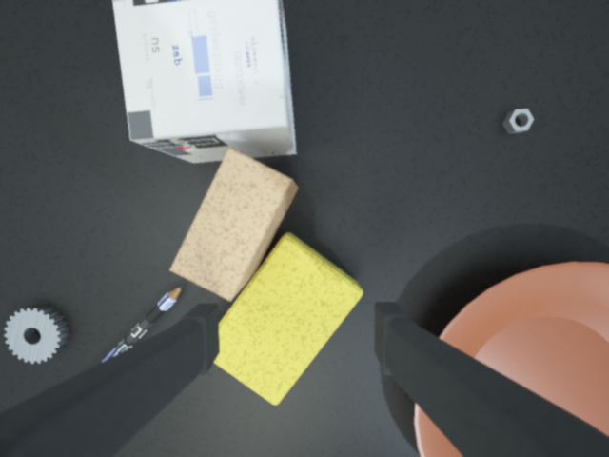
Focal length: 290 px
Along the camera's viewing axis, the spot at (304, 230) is 19.2 centimeters out.
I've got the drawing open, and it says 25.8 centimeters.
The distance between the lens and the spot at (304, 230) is 25.8 centimeters.
